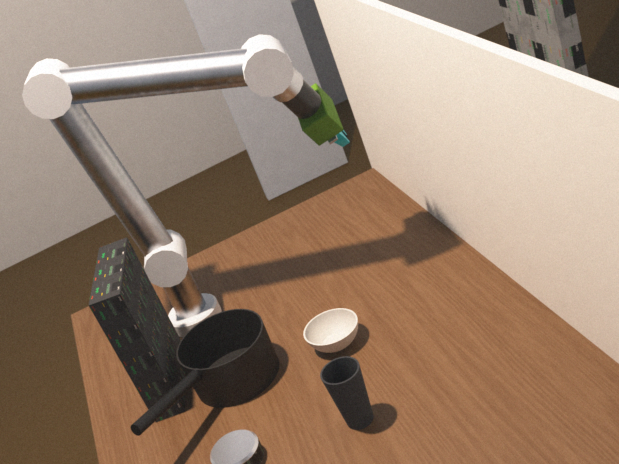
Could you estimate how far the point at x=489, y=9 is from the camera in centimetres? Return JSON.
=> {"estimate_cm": 451}
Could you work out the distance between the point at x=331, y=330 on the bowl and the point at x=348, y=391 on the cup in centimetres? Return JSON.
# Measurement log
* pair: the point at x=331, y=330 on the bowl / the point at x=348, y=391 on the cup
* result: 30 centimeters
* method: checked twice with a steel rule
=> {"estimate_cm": 30}
